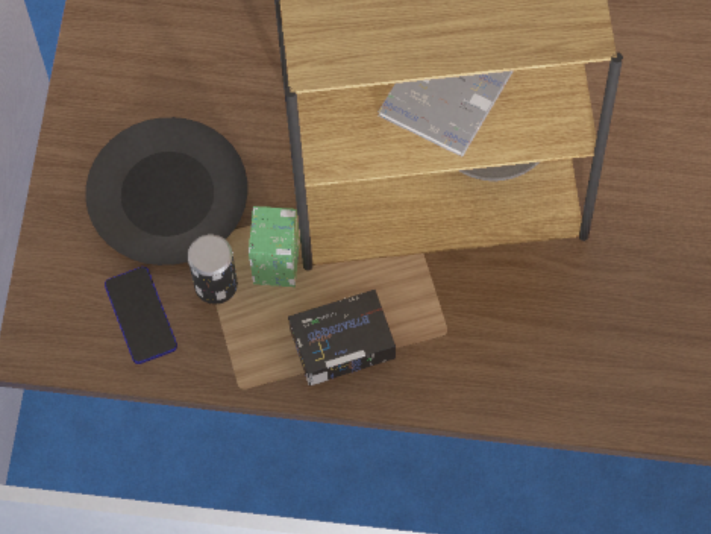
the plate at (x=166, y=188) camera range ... 3.48 meters
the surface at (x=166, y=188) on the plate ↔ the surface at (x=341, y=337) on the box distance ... 0.39 meters
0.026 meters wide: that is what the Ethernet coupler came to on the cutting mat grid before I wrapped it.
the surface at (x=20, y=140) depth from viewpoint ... 4 meters
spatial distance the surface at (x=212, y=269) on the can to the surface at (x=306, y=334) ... 0.17 meters
